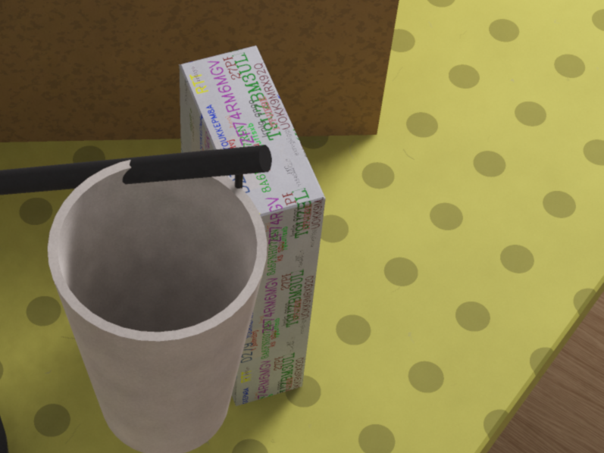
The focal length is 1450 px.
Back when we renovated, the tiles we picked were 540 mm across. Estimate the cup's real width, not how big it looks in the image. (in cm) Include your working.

Distance from the camera ≈ 44.2 cm
Edges: (53, 281), (247, 330)
Span in pixels = √((247 - 53)² + (330 - 281)²) = 200 px
Physical span = distance from the camera · span in pixels / focal length = 44.2 · 200 / 1450 = 6.1 cm
